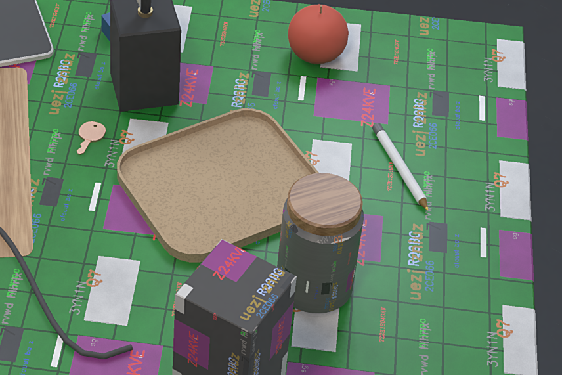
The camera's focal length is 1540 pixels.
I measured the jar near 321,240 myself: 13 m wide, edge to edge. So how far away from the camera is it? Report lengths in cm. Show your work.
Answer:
13 m can't be right, so I'll go by the picture.
Physical size ≈ 7.2 cm
Edge pixels: (280, 237), (358, 249)
Size in pixels = √((358 − 280)² + (249 − 237)²) = 79 px
Distance from the camera = focal length × physical size / size in pixels = 1540 × 7.2 / 79 = 140.4 cm
